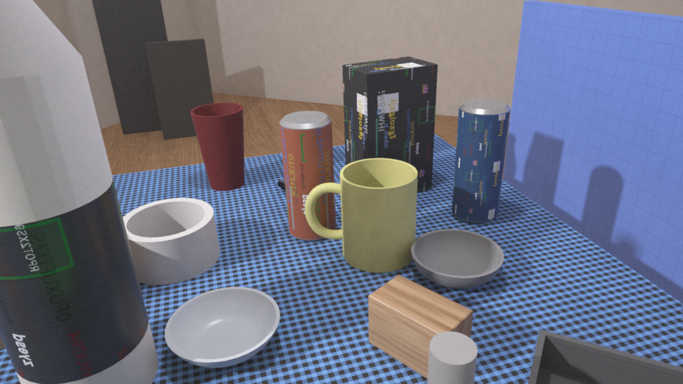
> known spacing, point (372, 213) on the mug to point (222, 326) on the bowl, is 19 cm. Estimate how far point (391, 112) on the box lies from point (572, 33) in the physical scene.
39.3 cm
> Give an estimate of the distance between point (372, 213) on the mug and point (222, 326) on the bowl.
19 cm
